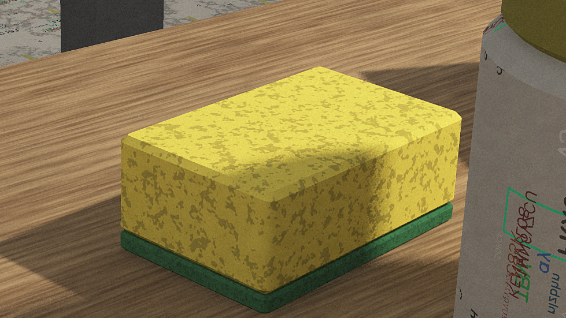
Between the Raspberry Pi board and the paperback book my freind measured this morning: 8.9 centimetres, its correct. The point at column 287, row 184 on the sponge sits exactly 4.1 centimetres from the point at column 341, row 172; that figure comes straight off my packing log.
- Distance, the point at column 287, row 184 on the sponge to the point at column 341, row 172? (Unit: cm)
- 4.1 centimetres.
